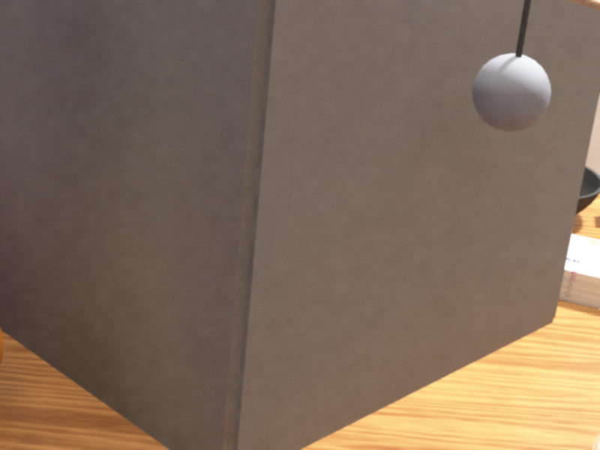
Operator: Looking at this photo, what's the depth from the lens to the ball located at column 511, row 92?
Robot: It's 0.673 meters away.
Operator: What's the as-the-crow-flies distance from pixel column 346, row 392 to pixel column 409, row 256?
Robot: It's about 0.093 meters.
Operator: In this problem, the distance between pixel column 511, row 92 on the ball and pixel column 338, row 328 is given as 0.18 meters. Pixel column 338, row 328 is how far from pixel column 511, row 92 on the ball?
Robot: From what you told me, 0.18 meters.
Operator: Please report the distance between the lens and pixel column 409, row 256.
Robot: That's 0.788 meters.
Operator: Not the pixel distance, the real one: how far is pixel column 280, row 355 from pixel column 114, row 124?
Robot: 0.165 meters
